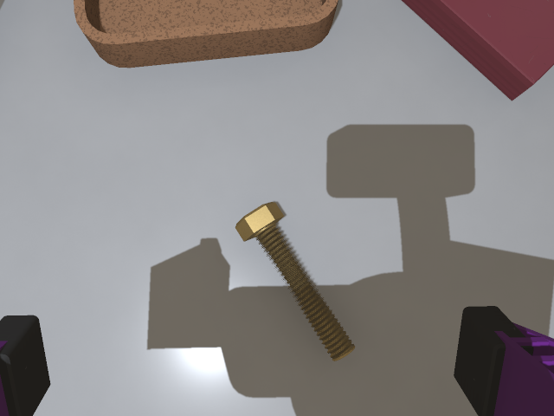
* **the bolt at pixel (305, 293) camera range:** 11.1in
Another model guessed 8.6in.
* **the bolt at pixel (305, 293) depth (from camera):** 11.1in
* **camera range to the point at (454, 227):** 12.2in
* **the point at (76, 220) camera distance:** 11.9in
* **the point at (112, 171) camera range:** 12.2in
